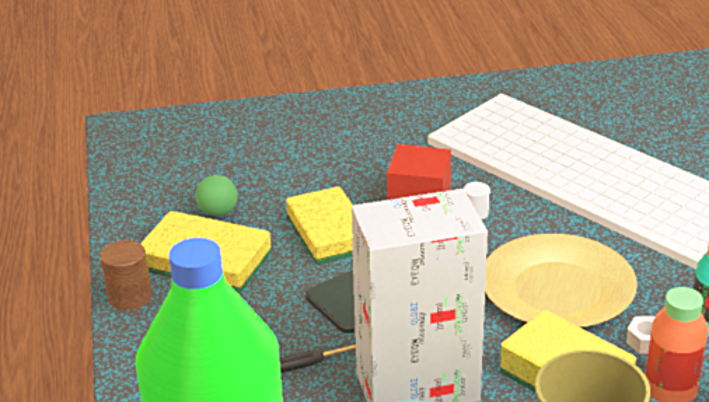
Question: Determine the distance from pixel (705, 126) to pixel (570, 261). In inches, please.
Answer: 12.8 in

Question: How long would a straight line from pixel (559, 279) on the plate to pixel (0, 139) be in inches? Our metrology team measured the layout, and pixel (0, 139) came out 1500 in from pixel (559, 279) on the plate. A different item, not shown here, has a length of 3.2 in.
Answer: Roughly 85 in. The 1500 in figure must have the wrong number or unit.

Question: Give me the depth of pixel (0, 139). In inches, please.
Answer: 122.3 in

